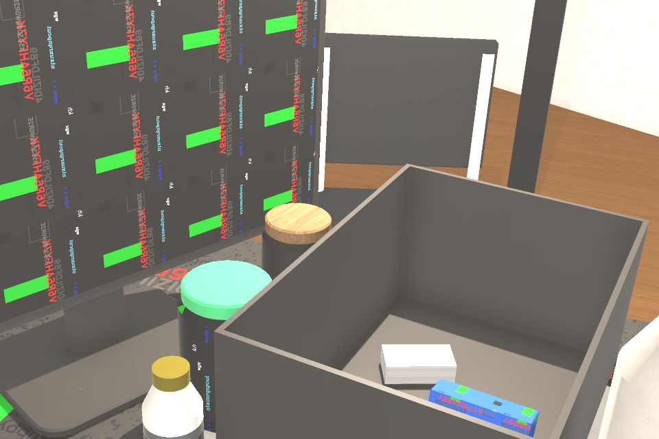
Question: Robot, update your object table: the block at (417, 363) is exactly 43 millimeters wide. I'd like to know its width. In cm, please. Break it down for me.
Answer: Physical size = 4.3 cm (given)
No estimate is needed, so the answer is 4.3 cm.
